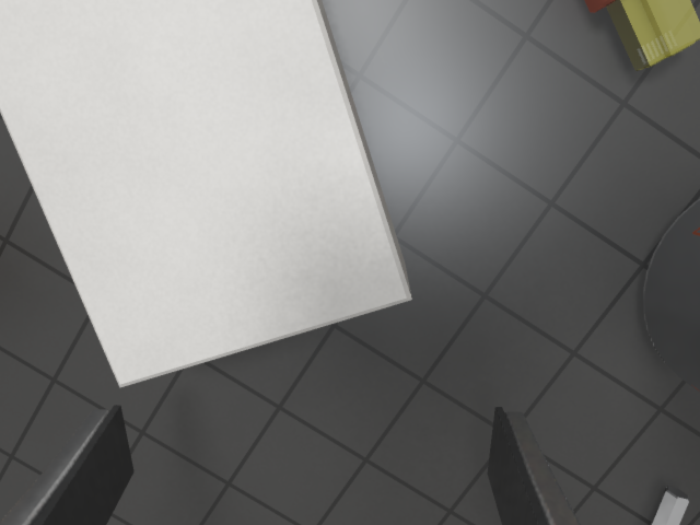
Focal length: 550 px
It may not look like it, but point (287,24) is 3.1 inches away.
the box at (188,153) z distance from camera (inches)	3.3
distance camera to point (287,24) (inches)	3.1
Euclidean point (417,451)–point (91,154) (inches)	3.6
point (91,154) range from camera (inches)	3.3
